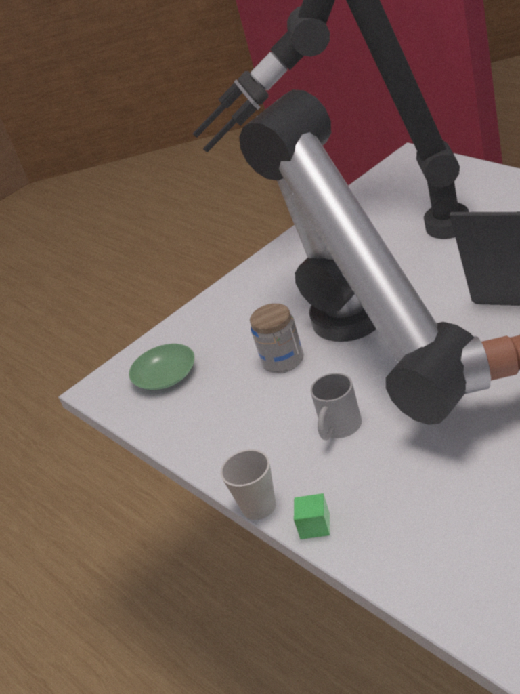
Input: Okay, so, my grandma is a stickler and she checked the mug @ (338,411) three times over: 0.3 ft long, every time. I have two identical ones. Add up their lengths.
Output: 0.6 ft
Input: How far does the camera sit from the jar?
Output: 5 ft
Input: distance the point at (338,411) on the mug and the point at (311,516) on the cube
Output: 0.6 ft
